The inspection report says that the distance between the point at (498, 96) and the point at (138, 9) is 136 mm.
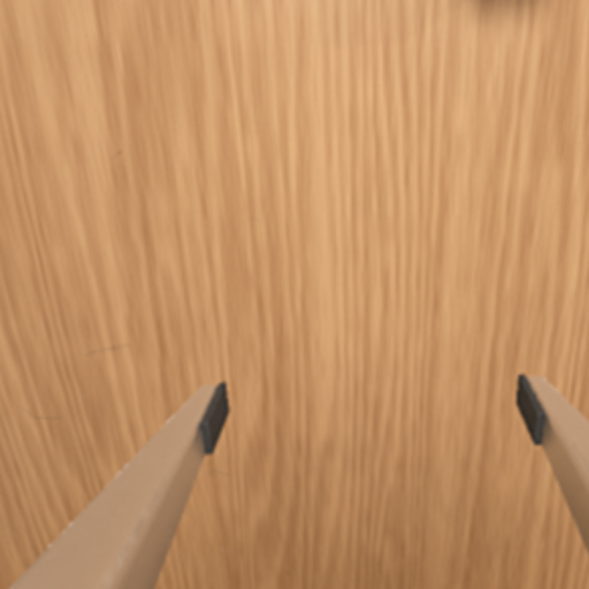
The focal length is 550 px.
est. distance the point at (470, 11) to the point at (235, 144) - 102 mm.
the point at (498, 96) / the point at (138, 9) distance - 136 mm.
